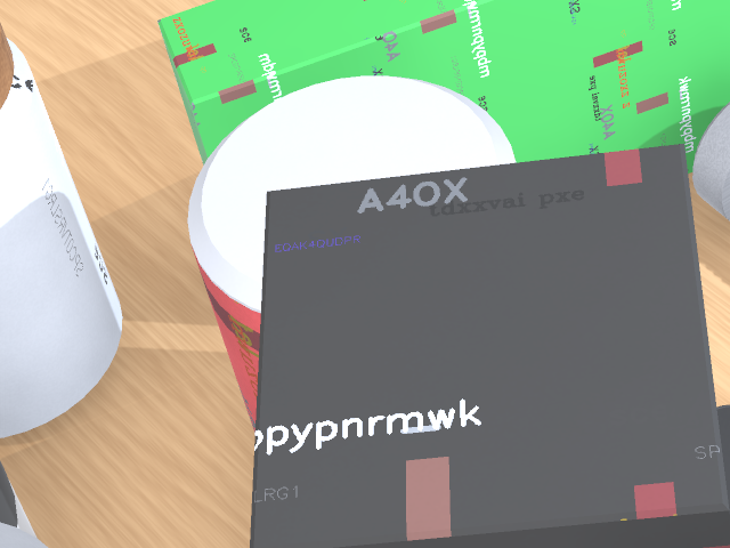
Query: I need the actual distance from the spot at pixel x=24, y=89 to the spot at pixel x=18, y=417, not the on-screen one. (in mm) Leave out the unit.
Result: 94
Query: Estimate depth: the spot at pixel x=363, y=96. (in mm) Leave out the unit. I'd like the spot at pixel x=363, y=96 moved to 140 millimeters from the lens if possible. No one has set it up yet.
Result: 517
